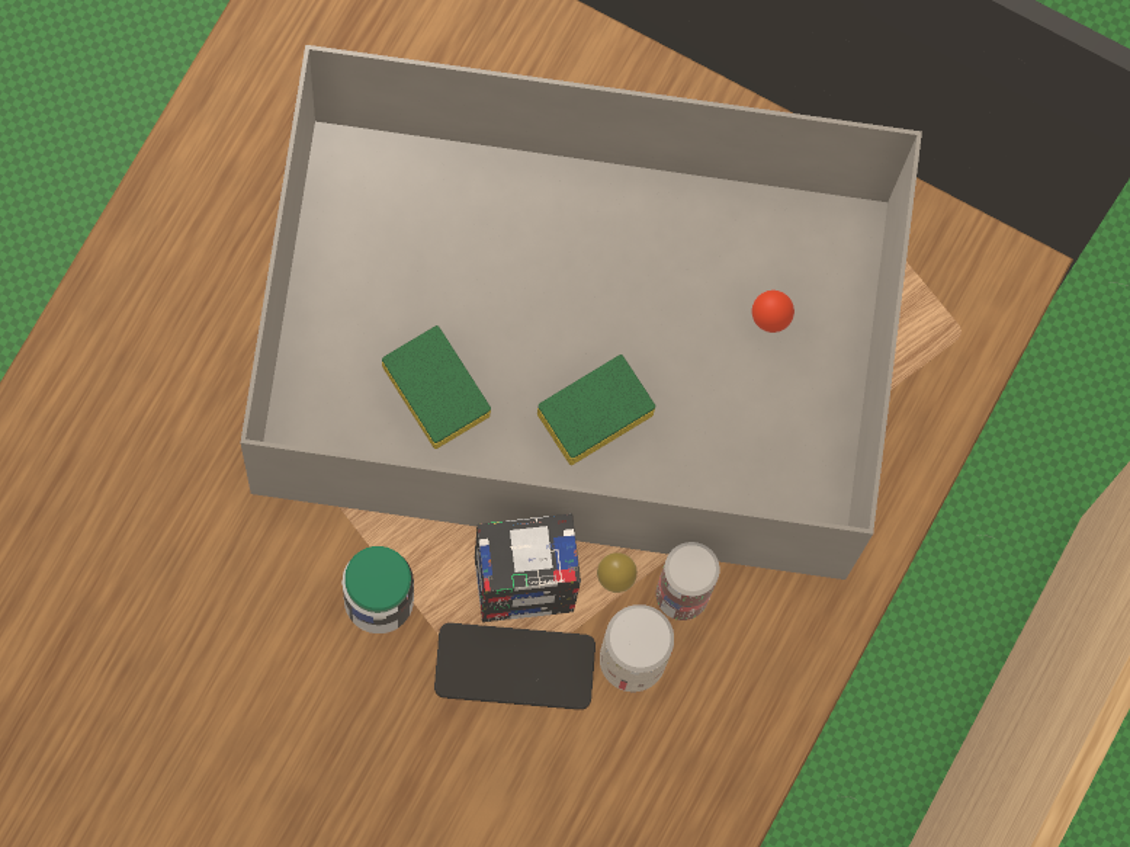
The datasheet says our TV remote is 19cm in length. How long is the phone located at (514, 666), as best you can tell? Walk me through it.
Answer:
Distance ~ 350.9 cm
Endpoints: (438, 659), (592, 672)
Apparent size = sqrt((592 - 438)**2 + (672 - 659)**2) = 155 px
Focal length ~ 3550 px
True size = distance * apparent size / focal length = 350.9 * 155 / 3550 = 15.3 cm
